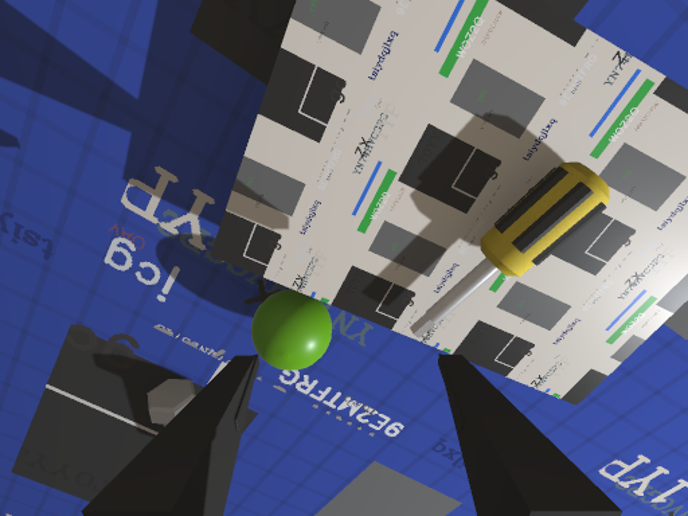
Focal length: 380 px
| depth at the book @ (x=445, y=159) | 141 millimetres |
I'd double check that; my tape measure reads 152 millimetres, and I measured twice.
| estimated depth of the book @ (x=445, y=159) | 152 millimetres |
